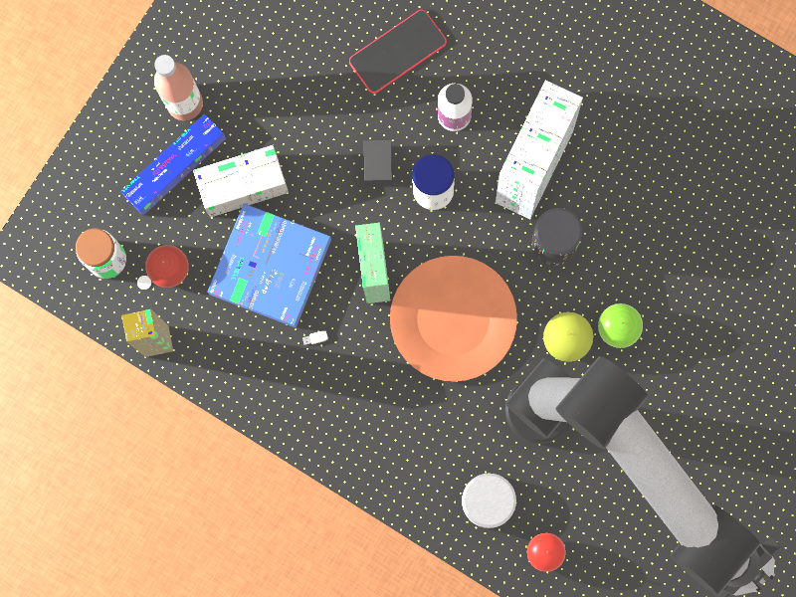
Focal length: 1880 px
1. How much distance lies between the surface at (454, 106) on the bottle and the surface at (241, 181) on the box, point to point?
Looks like 1.2 feet.
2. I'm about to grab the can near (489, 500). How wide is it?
Around 0.3 feet across.
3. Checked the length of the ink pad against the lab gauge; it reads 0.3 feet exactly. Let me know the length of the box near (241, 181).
0.4 feet end to end.
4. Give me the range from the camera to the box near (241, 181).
9.9 feet, roughly.
